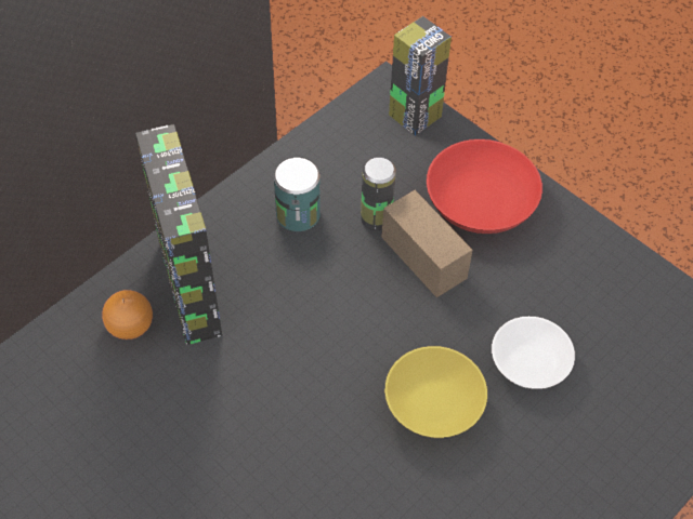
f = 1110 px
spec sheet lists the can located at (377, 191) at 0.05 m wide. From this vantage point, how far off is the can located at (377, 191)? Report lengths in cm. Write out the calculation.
Real size = 5.0 cm, as given
Edge pixels: (362, 192), (393, 195)
Size in the image = sqrt((393 - 362)^2 + (195 - 192)^2) = 31 px
Depth = focal length * real size / size in the image = 1110 * 5.0 / 31 = 179.0 cm
